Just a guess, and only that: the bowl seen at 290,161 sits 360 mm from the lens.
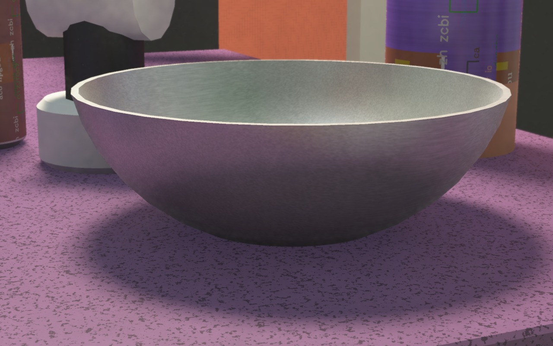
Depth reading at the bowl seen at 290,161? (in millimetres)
approximately 358 millimetres
